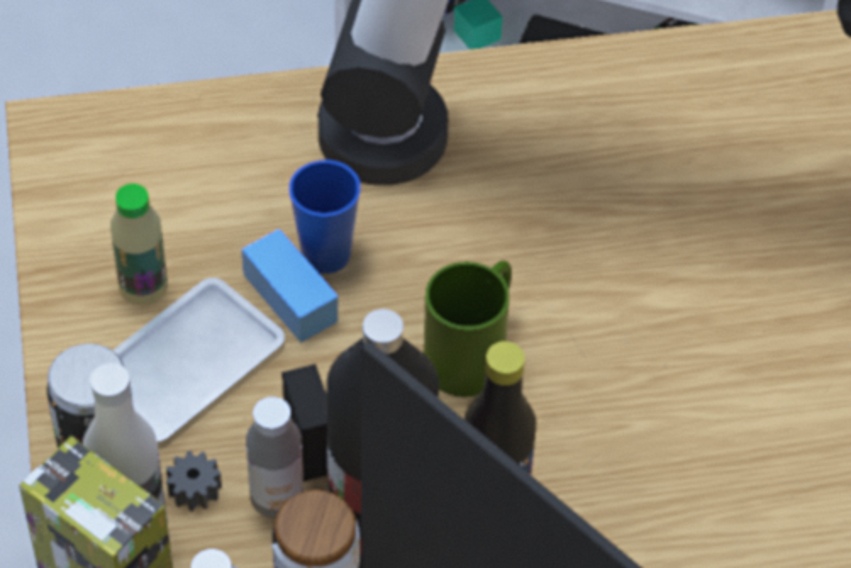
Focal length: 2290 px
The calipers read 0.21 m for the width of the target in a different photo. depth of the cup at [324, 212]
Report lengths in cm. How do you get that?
Real size ~ 5.7 cm
Edge pixels: (295, 223), (356, 210)
Size in the image = sqrt((356 - 295)**2 + (223 - 210)**2) = 62 px
Distance from the camera = focal length * real size / size in the image = 2290 * 5.7 / 62 = 210.5 cm
